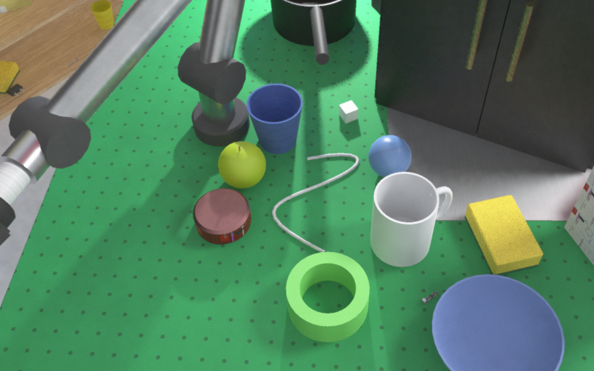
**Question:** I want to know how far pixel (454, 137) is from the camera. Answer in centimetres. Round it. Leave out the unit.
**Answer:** 111

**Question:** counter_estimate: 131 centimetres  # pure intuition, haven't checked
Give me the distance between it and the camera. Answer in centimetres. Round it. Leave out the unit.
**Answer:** 111

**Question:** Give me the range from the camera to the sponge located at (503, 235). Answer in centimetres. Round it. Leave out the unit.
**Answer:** 94

